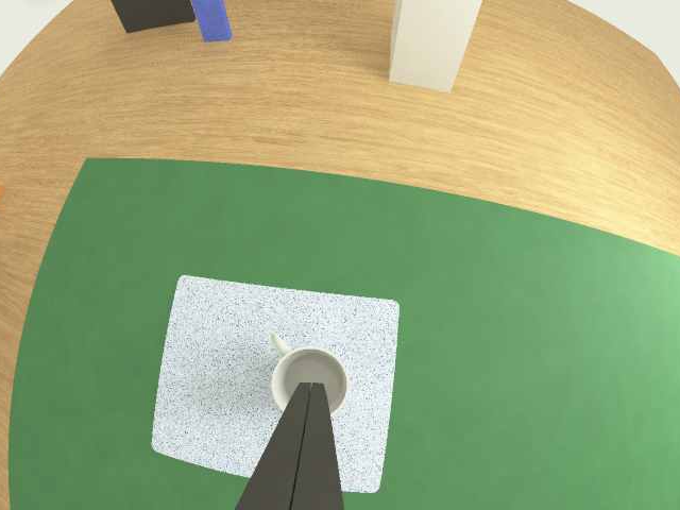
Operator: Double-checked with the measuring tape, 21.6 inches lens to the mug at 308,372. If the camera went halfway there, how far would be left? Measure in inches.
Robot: 10.8
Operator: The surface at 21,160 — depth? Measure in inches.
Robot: 67.6
